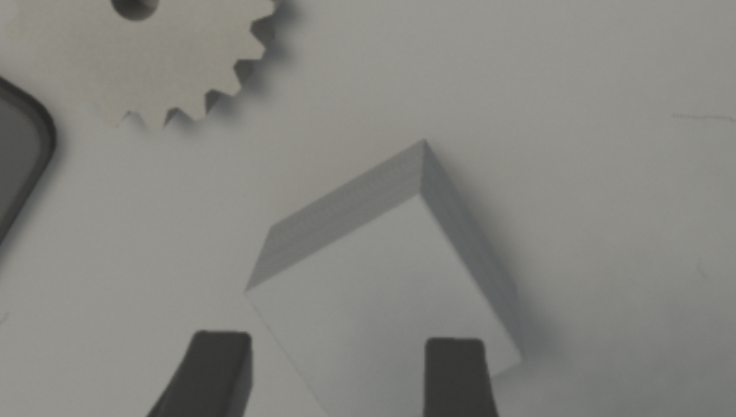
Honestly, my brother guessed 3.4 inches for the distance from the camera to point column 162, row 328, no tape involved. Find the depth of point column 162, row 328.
11.1 inches
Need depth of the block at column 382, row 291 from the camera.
9.3 inches
